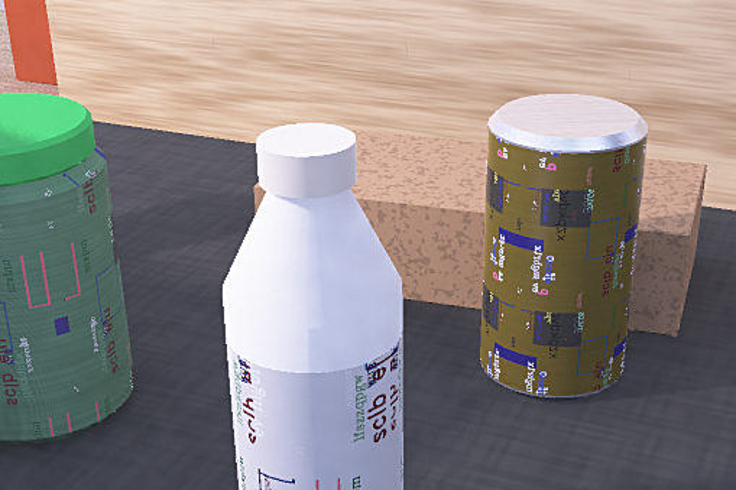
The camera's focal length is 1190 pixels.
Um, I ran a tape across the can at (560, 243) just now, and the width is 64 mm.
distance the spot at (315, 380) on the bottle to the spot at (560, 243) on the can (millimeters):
164
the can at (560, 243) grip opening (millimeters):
64
